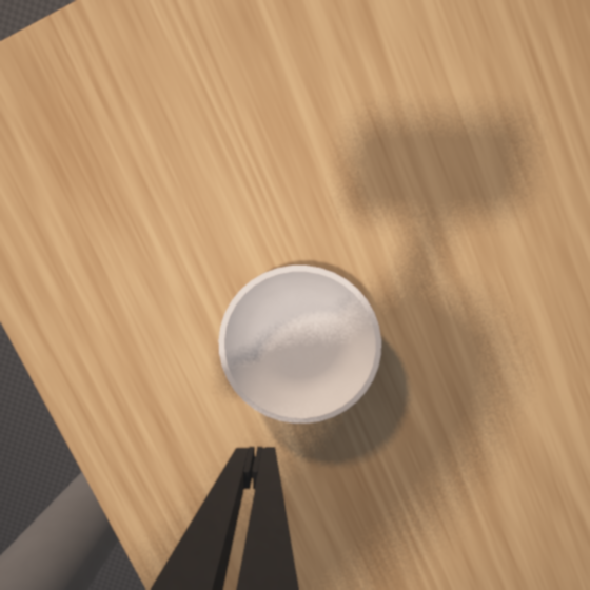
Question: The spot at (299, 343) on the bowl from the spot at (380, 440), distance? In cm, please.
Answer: 7.7 cm.

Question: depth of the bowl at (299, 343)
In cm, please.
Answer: 23 cm.

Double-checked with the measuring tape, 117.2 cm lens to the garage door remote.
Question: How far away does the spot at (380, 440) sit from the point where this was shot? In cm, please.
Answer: 24 cm.

